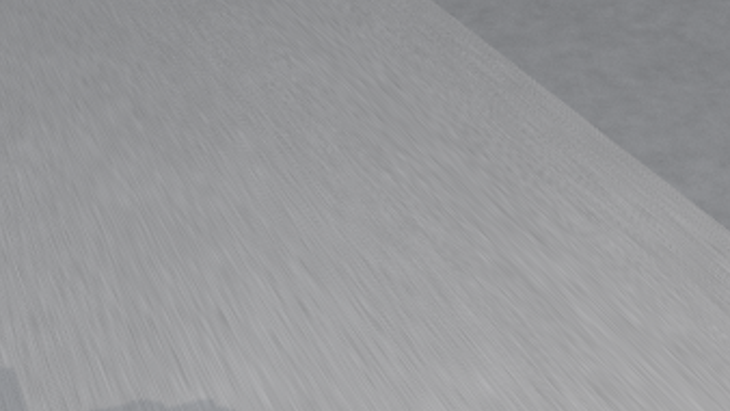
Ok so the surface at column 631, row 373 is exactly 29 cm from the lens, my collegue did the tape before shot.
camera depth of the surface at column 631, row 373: 29 cm.
